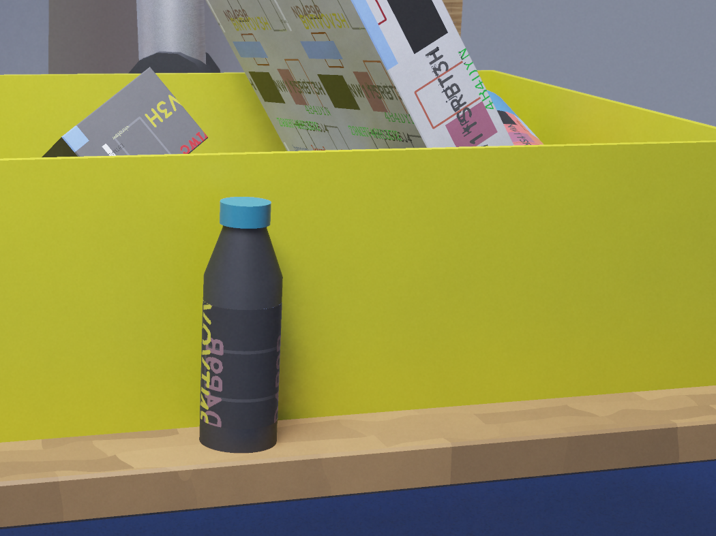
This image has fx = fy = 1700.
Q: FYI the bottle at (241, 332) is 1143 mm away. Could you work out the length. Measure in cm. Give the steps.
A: Distance = 114.3 cm (from the question)
Edges: (237, 452), (245, 197)
Size in the image = sqrt((245 - 237)**2 + (452 - 197)**2) = 255 px
True size = distance * size in the image / focal length = 114.3 * 255 / 1700 = 17.1 cm
